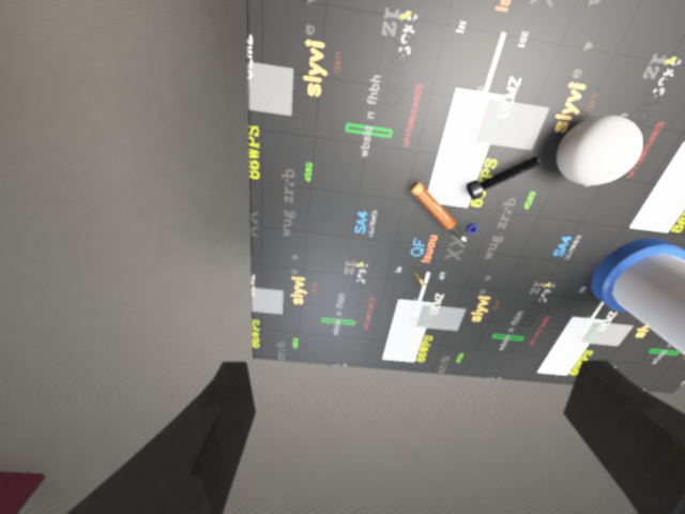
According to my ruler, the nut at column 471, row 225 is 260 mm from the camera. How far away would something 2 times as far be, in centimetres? 52
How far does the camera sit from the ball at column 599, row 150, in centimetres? 19.5
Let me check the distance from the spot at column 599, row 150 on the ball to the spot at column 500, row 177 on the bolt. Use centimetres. 5.9
